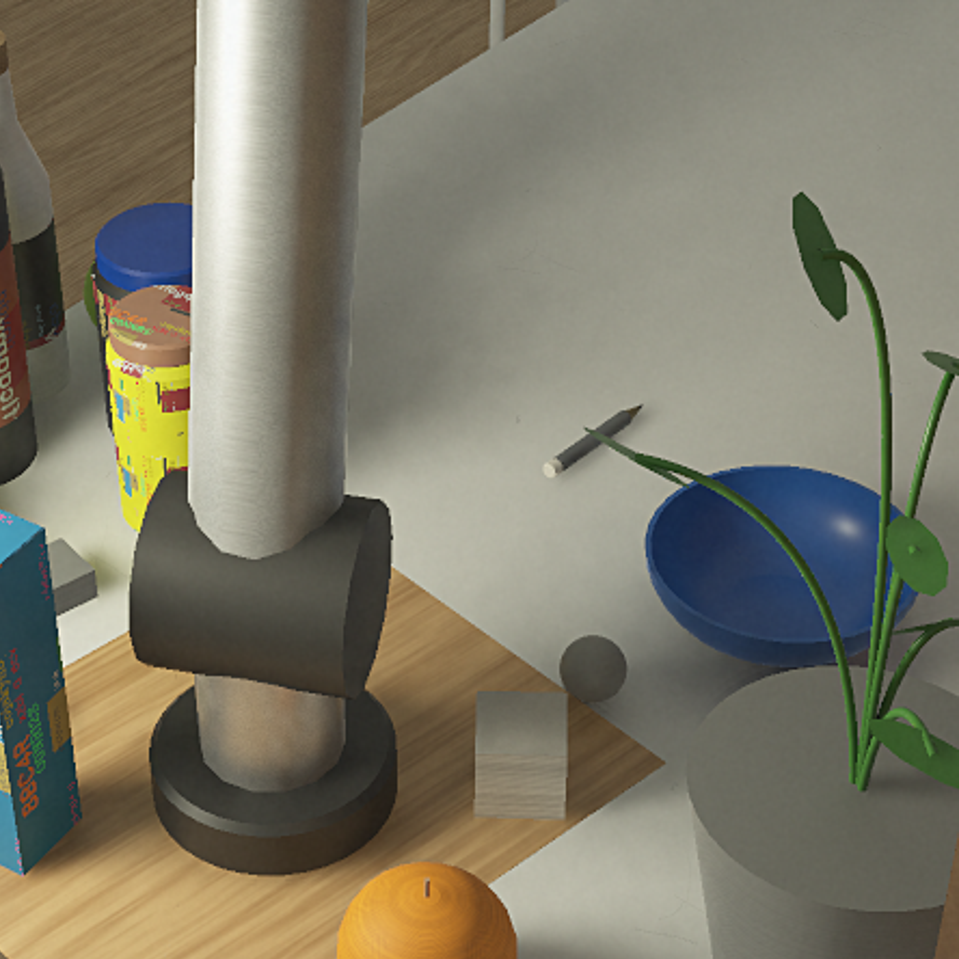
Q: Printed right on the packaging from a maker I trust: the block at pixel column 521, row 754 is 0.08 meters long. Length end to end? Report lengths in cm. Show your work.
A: Actual size ≈ 8.0 cm (from the question)
Answer: 8.0 cm
